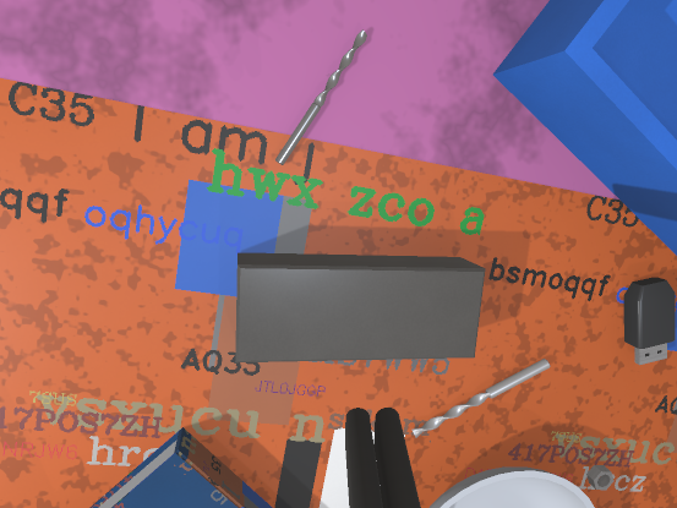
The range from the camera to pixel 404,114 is 179 millimeters.
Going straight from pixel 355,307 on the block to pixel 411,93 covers 82 millimeters.
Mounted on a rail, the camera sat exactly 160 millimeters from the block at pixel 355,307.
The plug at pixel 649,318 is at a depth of 200 millimeters.
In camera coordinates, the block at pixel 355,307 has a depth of 160 millimeters.
